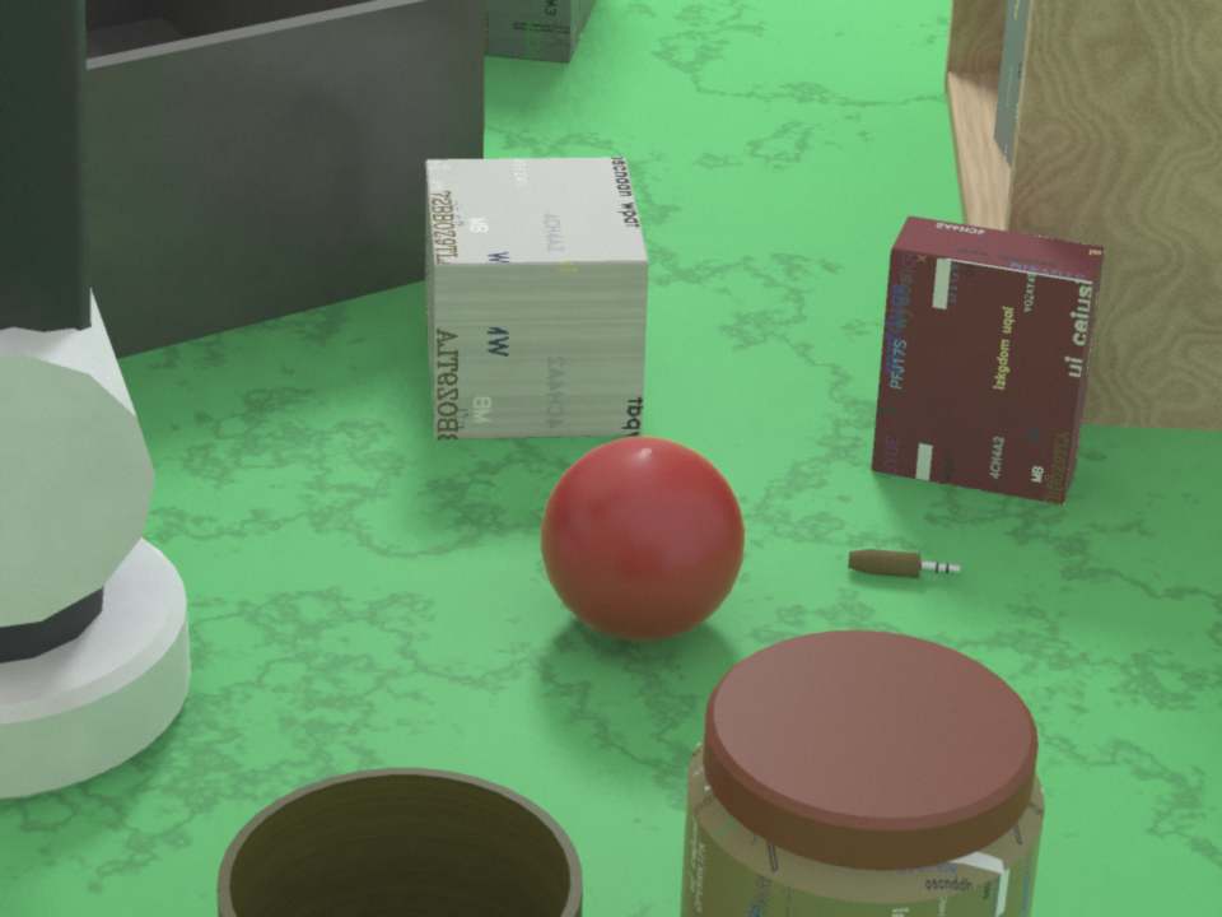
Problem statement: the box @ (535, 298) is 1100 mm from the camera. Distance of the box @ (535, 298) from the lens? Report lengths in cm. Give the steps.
Distance from the camera ≈ 110.0 cm (given)
Answer: 110.0 cm
